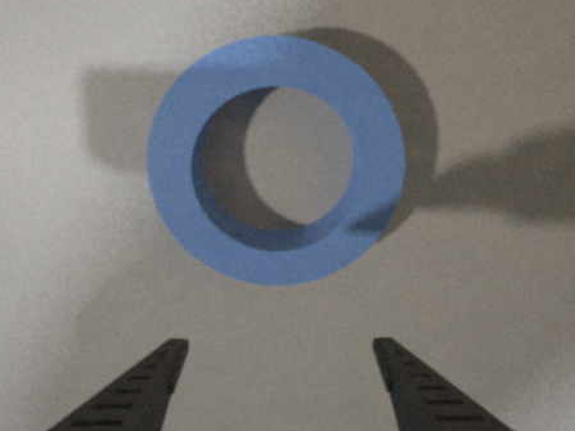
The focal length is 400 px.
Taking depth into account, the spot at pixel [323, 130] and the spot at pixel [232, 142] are 4.5 centimeters apart.
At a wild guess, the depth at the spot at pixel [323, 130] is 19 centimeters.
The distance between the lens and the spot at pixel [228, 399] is 25.7 centimeters.
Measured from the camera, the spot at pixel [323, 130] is 19.2 centimeters away.
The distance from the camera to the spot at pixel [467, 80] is 18.3 centimeters.
